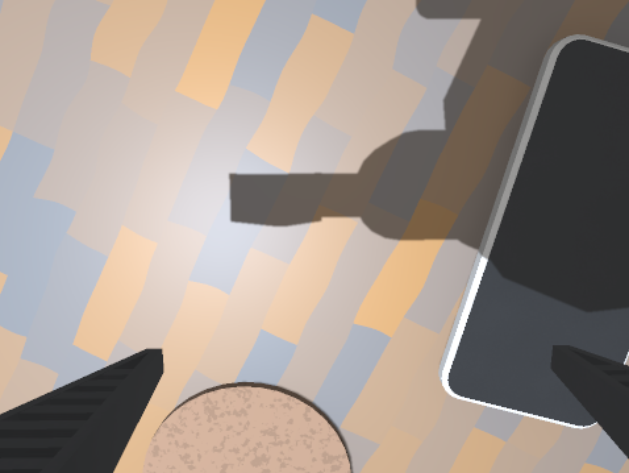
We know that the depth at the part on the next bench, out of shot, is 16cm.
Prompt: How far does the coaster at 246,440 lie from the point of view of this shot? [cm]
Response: 20.5

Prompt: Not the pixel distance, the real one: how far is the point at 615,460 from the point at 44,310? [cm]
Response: 25.4

